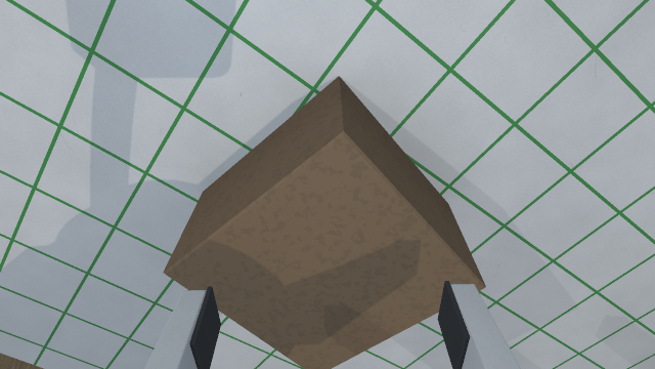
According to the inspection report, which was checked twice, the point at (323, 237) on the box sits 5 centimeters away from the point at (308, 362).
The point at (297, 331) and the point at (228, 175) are 5.2 centimeters apart.
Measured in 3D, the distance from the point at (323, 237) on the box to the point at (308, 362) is 5 centimeters.
